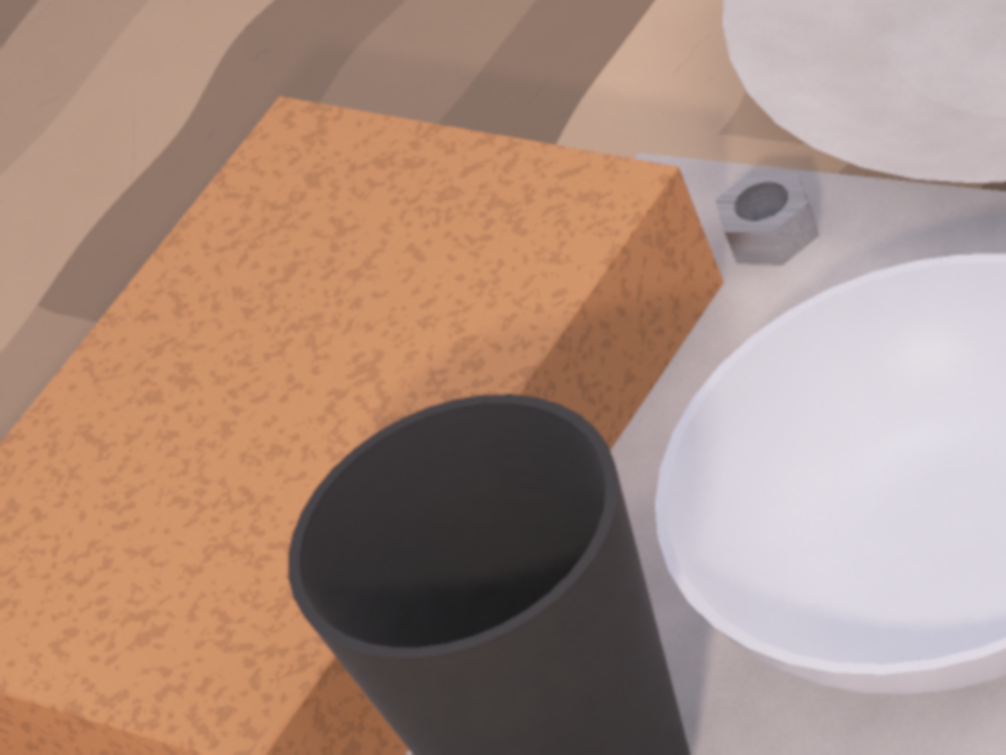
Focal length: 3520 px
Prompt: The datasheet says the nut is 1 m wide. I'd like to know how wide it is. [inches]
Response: 1 m can't be right. It looks like about 1 in.

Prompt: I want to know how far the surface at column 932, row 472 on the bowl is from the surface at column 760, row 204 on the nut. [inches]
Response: 5 in.

